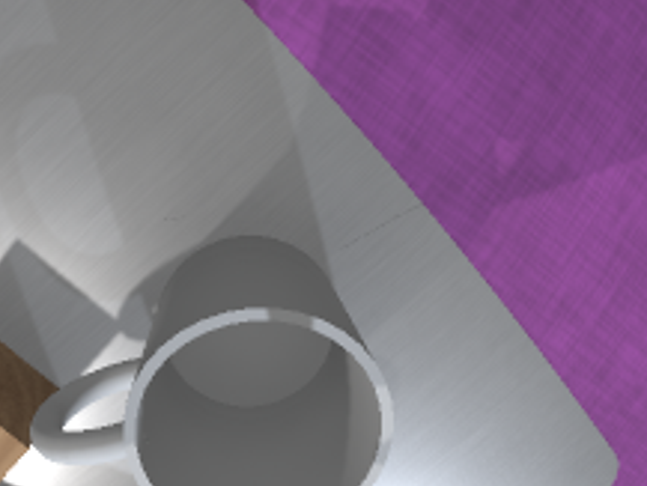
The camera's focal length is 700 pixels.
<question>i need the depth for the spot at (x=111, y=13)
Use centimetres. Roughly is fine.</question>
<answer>22 cm</answer>
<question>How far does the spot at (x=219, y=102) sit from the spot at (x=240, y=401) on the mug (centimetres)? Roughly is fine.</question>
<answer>11 cm</answer>
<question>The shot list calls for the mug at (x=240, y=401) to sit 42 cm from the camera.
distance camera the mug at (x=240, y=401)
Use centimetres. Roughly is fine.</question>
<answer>25 cm</answer>
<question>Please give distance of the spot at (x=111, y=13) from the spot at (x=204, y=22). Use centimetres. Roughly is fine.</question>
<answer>3 cm</answer>
